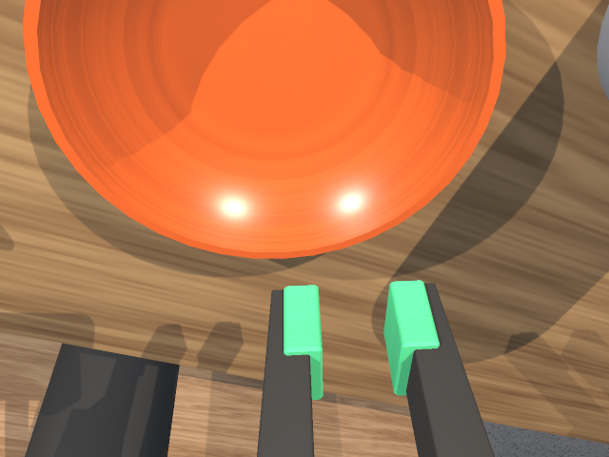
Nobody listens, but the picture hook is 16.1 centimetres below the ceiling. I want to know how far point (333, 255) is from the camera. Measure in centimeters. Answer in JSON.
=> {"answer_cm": 21.9}
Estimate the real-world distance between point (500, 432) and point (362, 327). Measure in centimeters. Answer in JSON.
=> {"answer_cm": 230.4}
